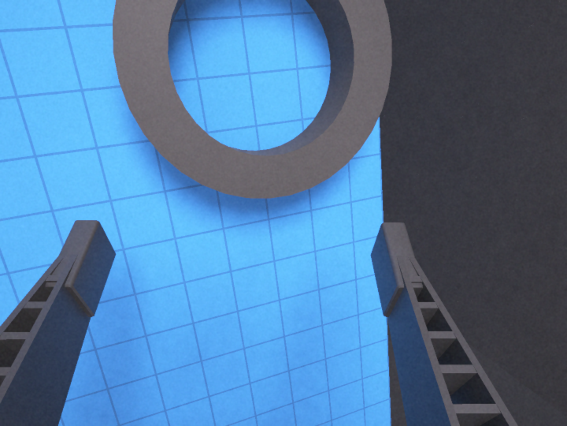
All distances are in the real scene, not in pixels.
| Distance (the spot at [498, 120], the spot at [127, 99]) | 0.393m. |
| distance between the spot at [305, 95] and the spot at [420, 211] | 0.43m. |
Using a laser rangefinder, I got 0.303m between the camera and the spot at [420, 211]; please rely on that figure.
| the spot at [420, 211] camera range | 0.303m. |
